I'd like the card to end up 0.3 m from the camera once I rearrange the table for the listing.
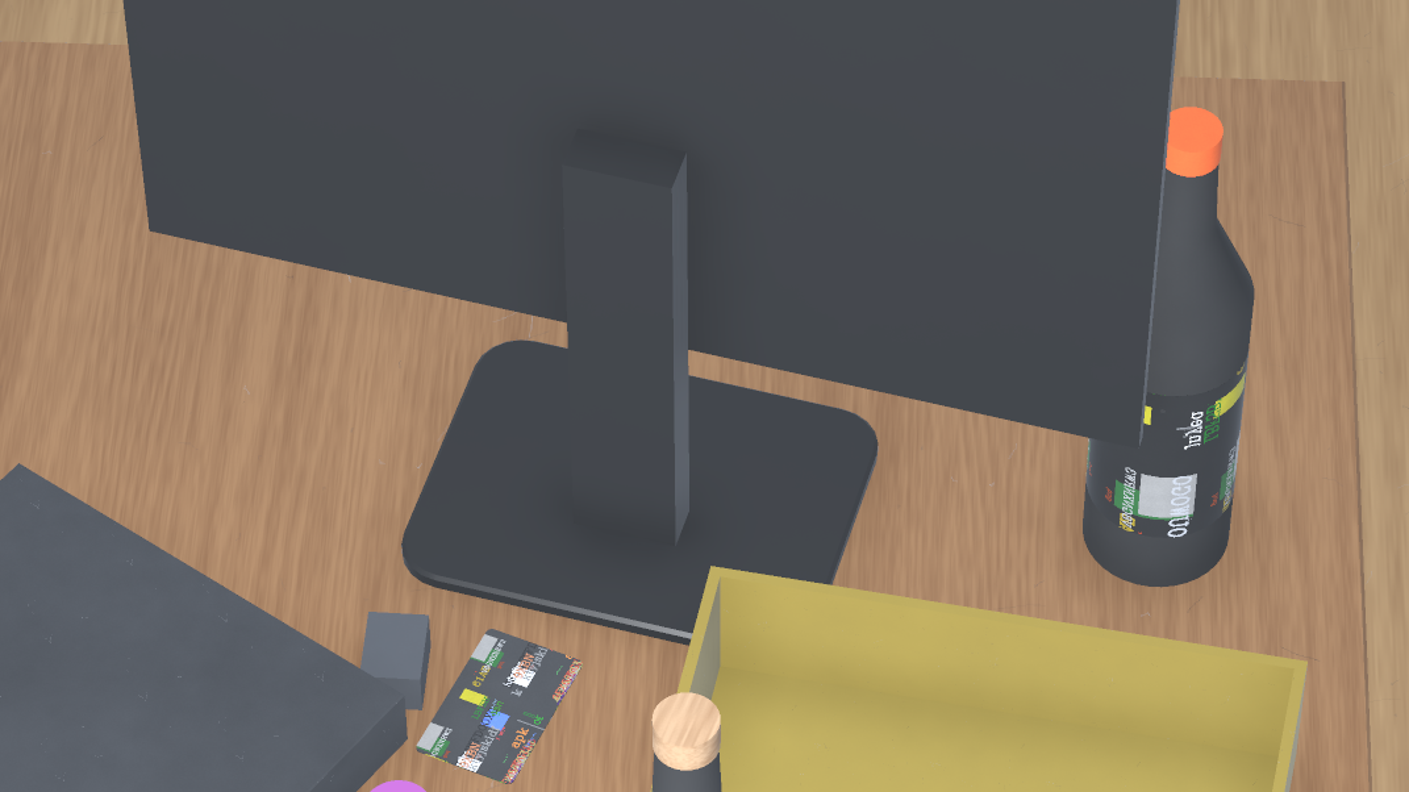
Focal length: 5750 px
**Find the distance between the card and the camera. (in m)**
2.9

